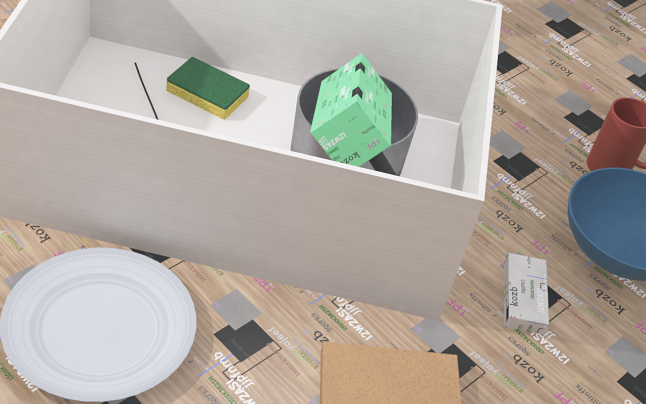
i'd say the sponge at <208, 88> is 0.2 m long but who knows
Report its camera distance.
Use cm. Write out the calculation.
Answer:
True size ~ 11.0 cm
Opposite edges: (175, 71), (240, 104)
Size in pixels = sqrt((240 - 175)**2 + (104 - 71)**2) = 73 px
Focal length ~ 1030 px
Distance from the camera = focal length * true size / size in pixels = 1030 * 11.0 / 73 = 155.2 cm
